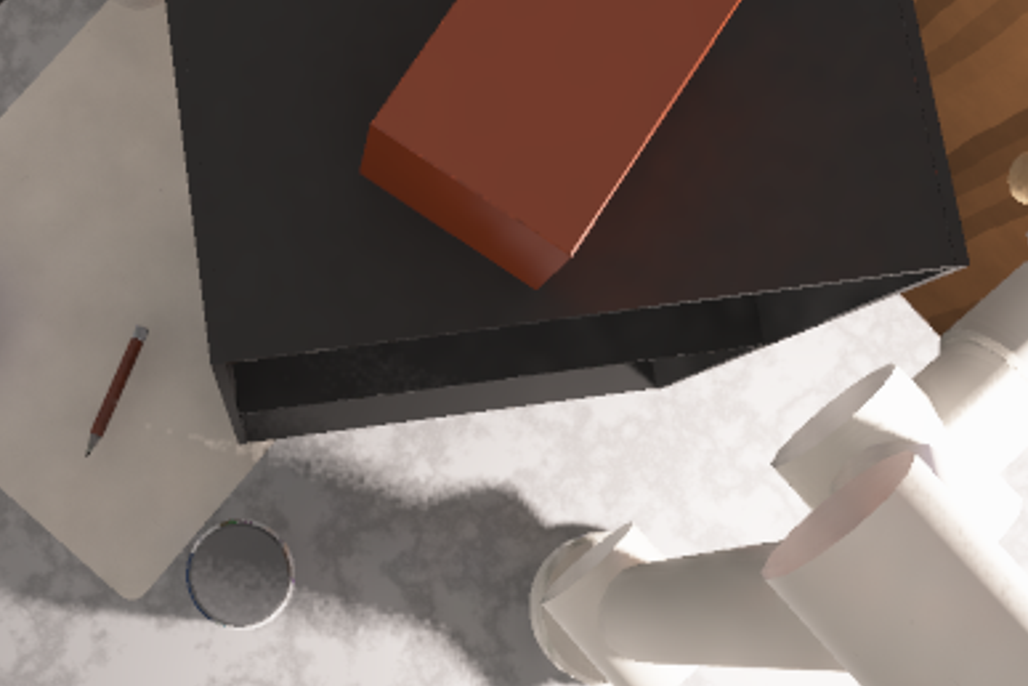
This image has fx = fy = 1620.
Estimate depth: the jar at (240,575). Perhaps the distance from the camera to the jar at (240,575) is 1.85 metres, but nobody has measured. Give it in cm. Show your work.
True size ≈ 6.4 cm
Edges: (202, 612), (277, 537)
Size in the image = sqrt((277 - 202)^2 + (612 - 537)^2) = 106 px
Depth = focal length * true size / size in the image = 1620 * 6.4 / 106 = 97.8 cm
